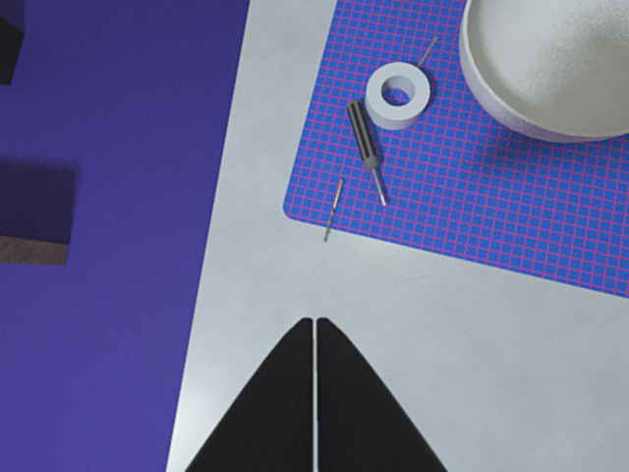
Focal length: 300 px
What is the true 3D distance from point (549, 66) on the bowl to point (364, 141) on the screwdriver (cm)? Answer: 19.6 centimetres
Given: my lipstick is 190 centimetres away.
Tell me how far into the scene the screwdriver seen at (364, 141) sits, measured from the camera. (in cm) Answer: 28 centimetres
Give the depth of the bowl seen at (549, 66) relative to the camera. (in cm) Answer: 28.7 centimetres
